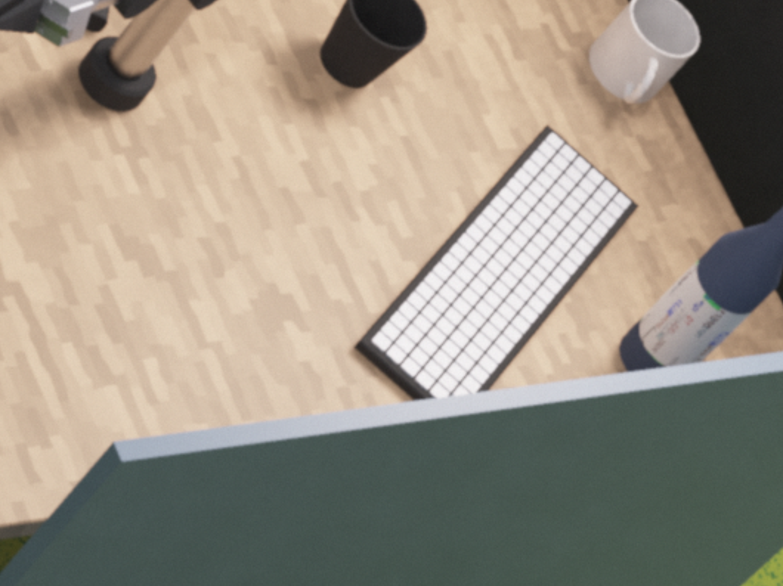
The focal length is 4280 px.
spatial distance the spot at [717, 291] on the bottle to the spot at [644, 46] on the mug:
1.3 ft
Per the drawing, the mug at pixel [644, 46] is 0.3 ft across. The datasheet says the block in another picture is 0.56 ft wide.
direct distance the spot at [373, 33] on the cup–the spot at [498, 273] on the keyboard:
1.1 ft
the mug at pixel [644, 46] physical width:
0.3 ft
